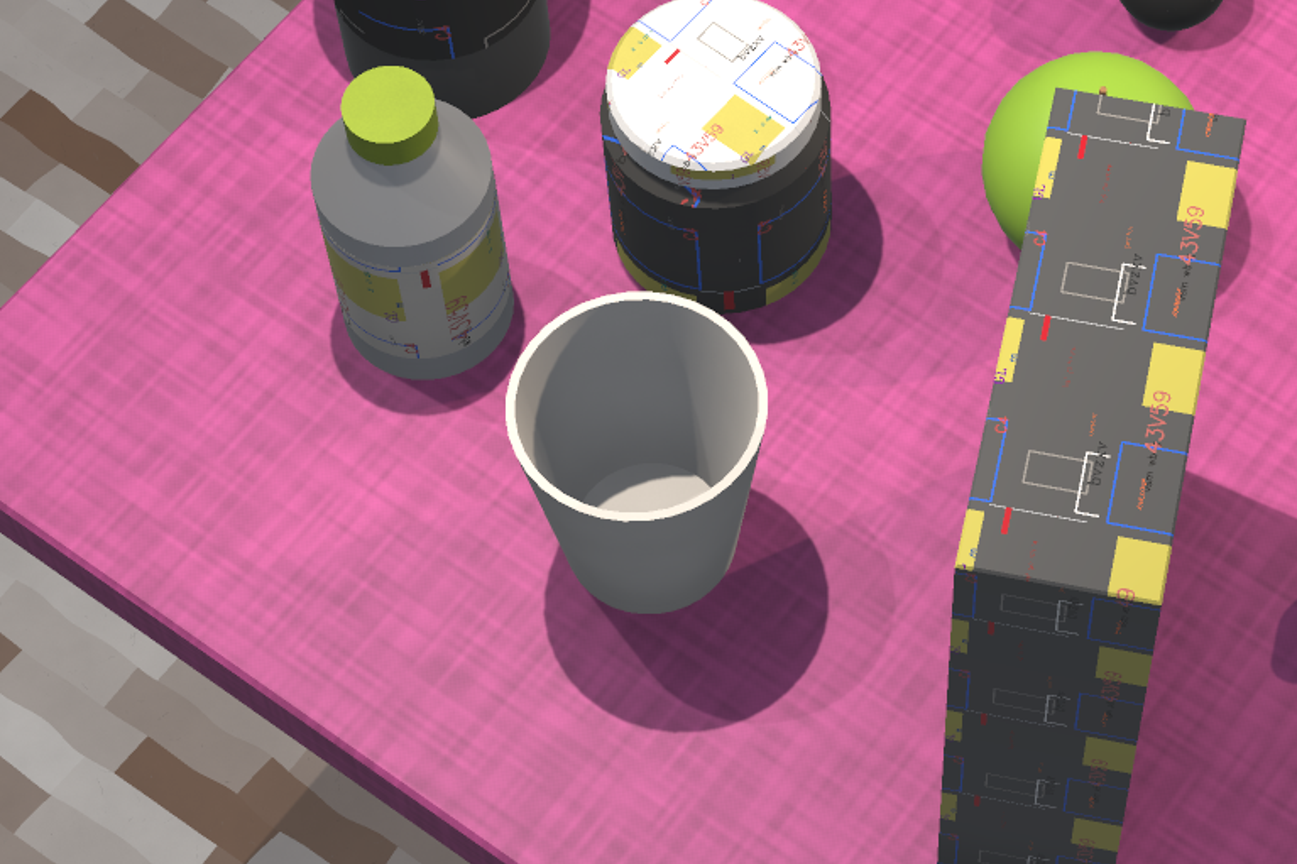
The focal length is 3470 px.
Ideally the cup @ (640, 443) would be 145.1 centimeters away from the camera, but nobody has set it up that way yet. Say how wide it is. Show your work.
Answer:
Distance ≈ 109.0 cm
Opposite edges: (540, 501), (767, 388)
Apparent size = √((767 − 540)² + (501 − 388)²) = 254 px
True size = distance × apparent size ÷ focal length = 109.0 × 254 ÷ 3470 = 8.0 cm
